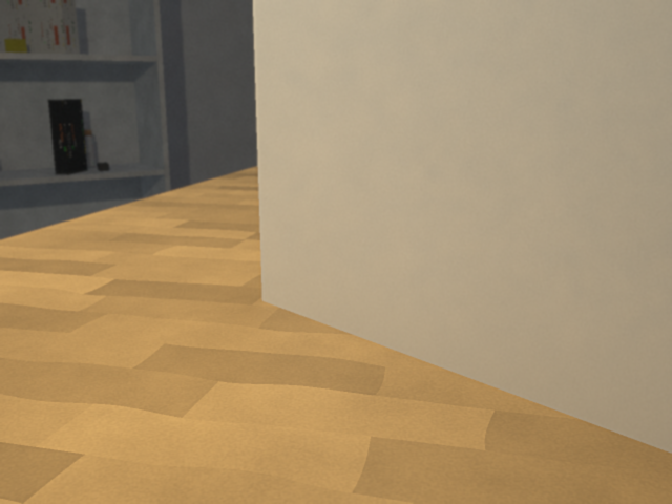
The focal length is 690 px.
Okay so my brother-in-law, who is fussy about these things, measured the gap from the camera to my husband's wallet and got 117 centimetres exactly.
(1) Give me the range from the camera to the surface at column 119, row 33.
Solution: 203 centimetres
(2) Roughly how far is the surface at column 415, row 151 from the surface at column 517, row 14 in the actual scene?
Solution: 4 centimetres
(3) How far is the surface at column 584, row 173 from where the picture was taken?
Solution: 15 centimetres
